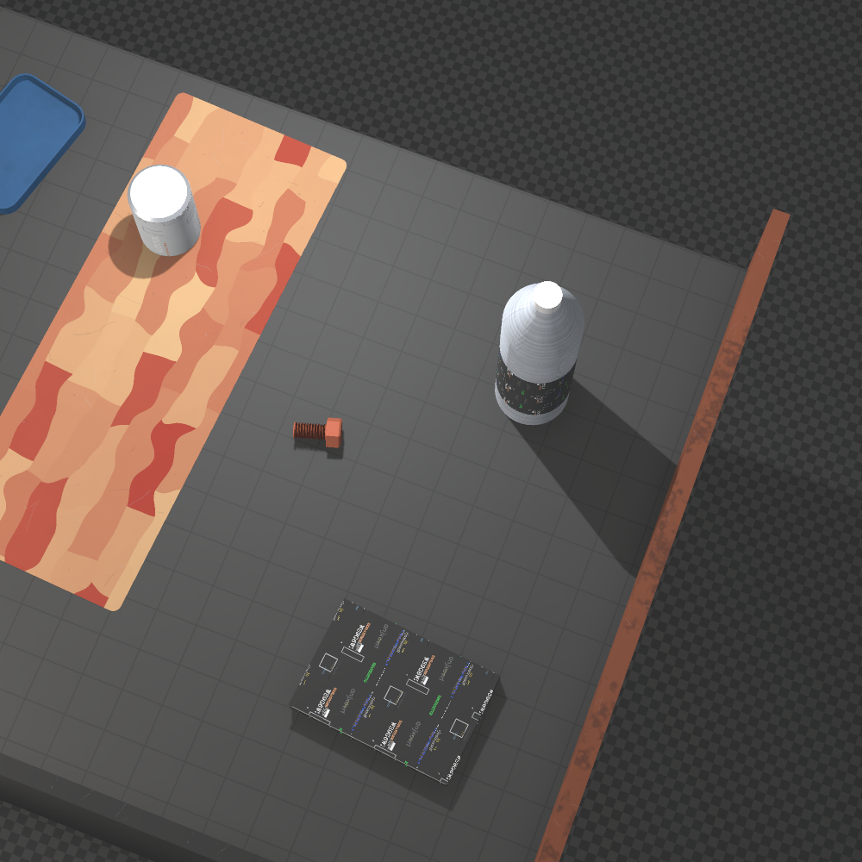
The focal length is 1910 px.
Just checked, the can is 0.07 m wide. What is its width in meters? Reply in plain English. 0.07 m
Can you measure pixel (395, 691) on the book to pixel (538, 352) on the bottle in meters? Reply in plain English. It comes to 0.41 m.
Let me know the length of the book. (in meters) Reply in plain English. It's 0.19 m long.
